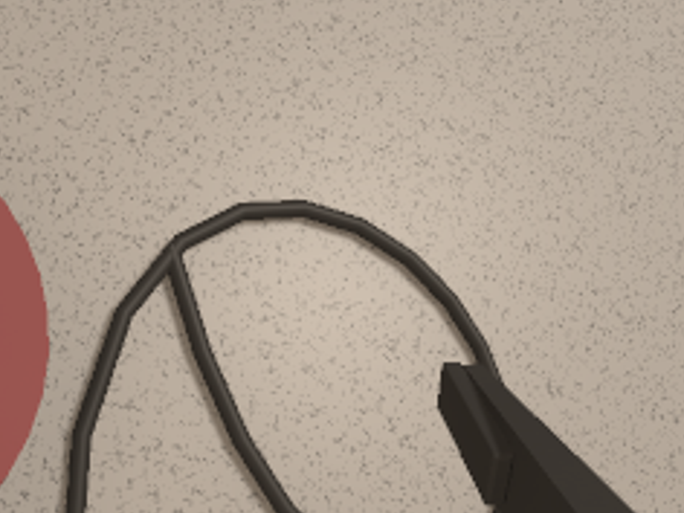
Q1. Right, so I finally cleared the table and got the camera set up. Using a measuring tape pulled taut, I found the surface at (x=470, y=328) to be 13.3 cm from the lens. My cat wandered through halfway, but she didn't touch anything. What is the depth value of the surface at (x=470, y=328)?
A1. 13.3 cm

